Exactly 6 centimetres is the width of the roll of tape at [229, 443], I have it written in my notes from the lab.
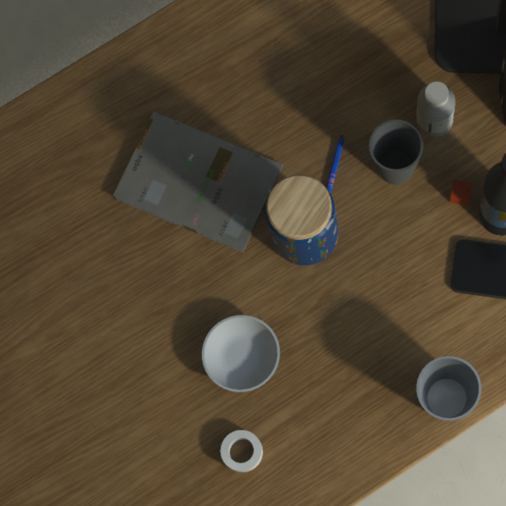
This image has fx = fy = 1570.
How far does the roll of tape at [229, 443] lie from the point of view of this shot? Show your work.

Physical size = 6.0 cm (as stated)
Edge pixels: (221, 451), (262, 451)
Apparent size = 262 − 221 = 41 px
Depth = focal length × physical size ÷ apparent size = 1570 × 6.0 ÷ 41 = 229.8 cm
